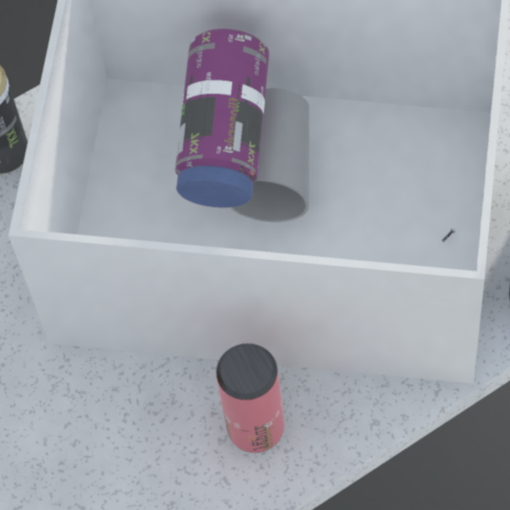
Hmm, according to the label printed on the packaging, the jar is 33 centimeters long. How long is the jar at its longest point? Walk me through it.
Actual size ~ 33.0 cm (from the question)
There's nothing to calculate: the length is 33.0 cm.
